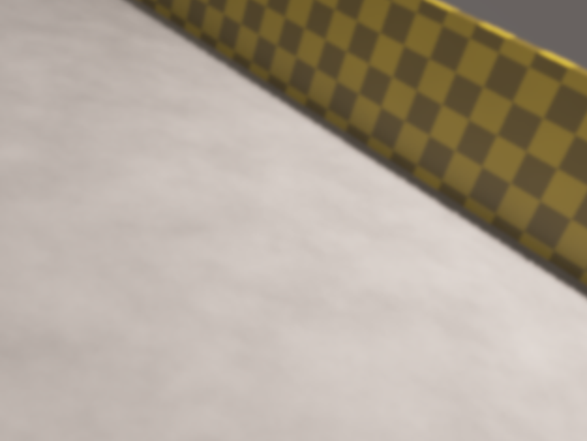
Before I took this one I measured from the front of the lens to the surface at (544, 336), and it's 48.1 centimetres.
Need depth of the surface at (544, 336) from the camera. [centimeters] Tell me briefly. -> The scene depth at the surface at (544, 336) is 48.1 cm.
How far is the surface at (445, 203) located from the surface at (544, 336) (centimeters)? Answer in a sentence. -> Measured in 3D, the distance from the surface at (445, 203) to the surface at (544, 336) is 17.4 cm.
